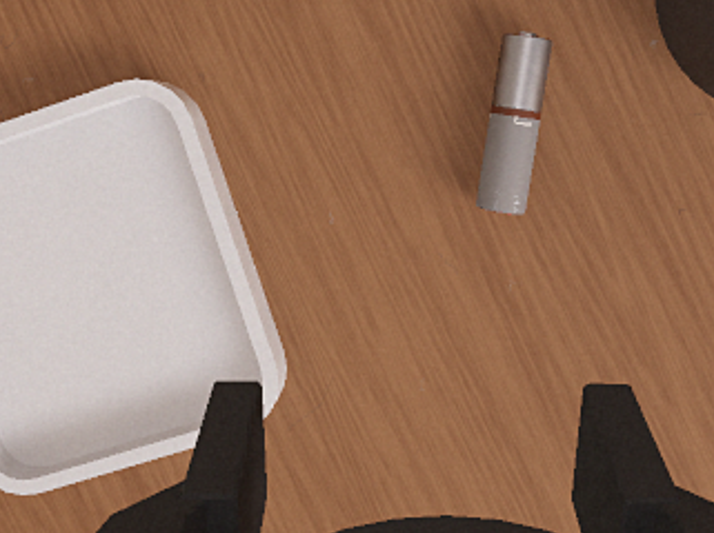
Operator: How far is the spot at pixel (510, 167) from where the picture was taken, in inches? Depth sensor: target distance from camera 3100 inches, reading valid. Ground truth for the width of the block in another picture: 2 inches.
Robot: It looks closer to 10 inches, so I'd double-check that 3100 inches.
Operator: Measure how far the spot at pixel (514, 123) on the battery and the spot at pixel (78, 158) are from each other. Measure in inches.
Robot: approx 5 inches
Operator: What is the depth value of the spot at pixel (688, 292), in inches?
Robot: 10 inches or so.
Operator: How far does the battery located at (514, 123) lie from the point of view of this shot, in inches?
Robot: Roughly 10 inches from the viewpoint.
